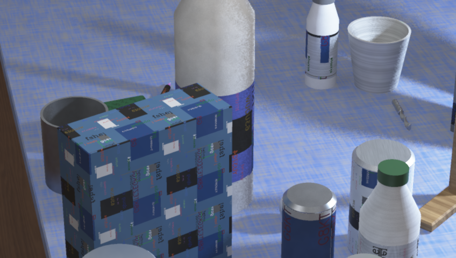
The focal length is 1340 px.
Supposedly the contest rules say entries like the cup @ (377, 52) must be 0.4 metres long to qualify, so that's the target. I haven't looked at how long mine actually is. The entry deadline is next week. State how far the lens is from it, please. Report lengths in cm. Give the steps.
Actual size ≈ 10.7 cm
Endpoints: (379, 16), (379, 93)
Size in the image = 93 - 16 = 77 px
Distance = focal length × actual size / size in the image = 1340 × 10.7 / 77 = 186.2 cm
